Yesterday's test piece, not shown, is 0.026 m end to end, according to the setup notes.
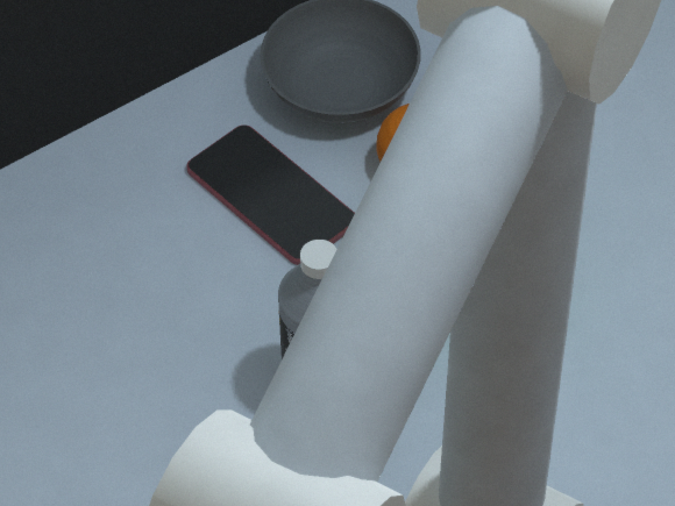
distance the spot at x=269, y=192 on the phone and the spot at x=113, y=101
0.45 m
